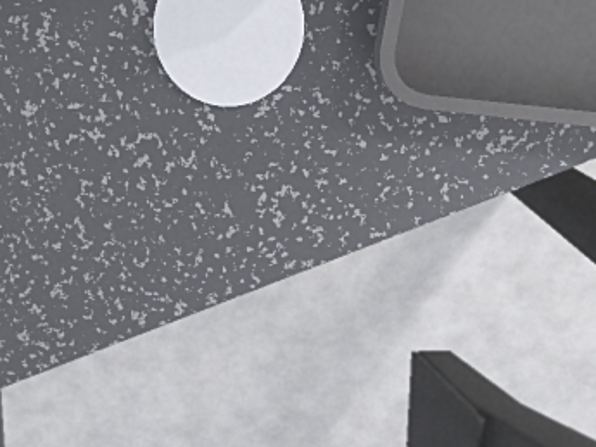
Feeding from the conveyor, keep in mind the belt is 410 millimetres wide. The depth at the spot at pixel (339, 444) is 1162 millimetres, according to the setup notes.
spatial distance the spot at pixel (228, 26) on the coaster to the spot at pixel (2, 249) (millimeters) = 167
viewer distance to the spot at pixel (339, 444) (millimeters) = 1162
